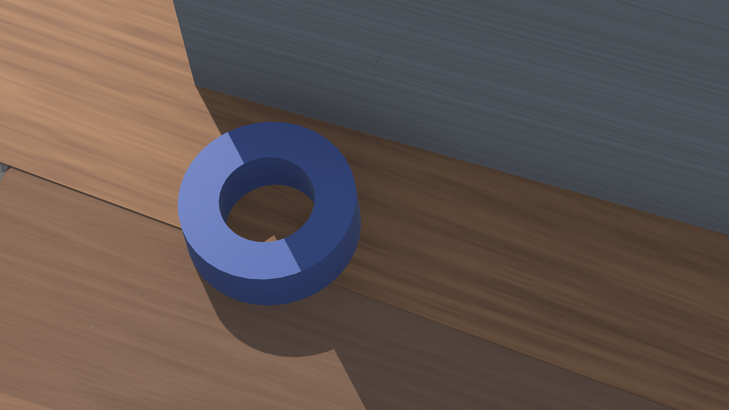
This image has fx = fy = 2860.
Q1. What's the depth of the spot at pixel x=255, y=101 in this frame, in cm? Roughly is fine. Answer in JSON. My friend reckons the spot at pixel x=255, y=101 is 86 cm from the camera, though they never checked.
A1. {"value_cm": 99}

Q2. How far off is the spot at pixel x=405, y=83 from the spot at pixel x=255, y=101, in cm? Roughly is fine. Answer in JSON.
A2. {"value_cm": 7}

